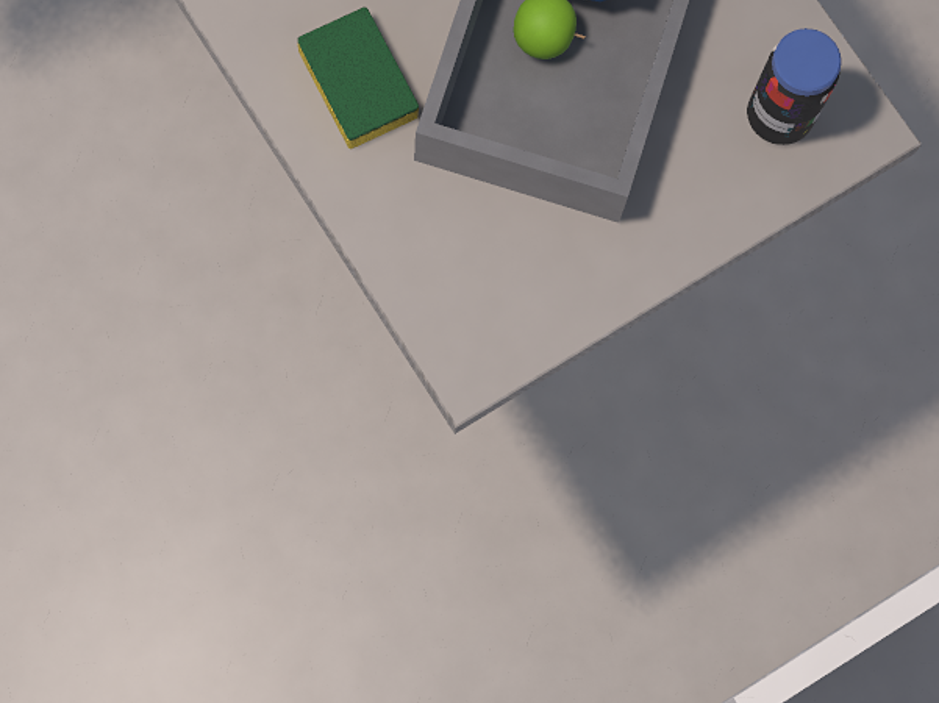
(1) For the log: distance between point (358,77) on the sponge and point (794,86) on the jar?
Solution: Approximately 0.4 metres
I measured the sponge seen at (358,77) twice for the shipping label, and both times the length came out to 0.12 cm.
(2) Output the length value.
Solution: It looks closer to 0.12 metres, so I'd double-check that 0.12 cm.
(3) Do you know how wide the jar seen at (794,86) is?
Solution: Approximately 0.06 metres
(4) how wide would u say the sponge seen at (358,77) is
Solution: Approximately 0.07 metres
